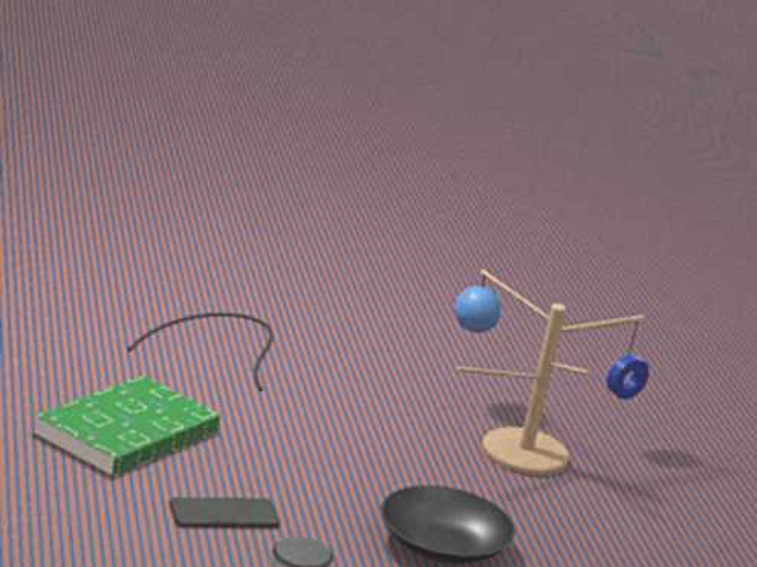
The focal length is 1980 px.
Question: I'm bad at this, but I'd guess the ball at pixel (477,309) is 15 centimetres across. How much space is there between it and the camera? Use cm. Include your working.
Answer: Real size ≈ 7.0 cm
Endpoints: (454, 309), (500, 309)
Size in the image = 500 - 454 = 46 px
Distance from the camera = focal length · real size / size in the image = 1980 · 7.0 / 46 = 301.3 cm
